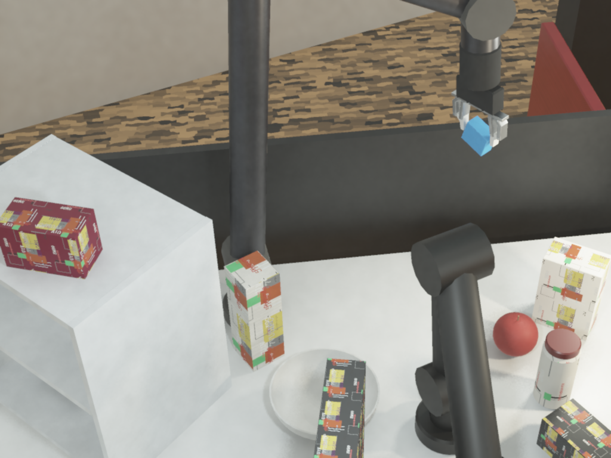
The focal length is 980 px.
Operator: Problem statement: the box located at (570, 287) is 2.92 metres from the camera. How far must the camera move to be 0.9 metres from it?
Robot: 2.02 metres.
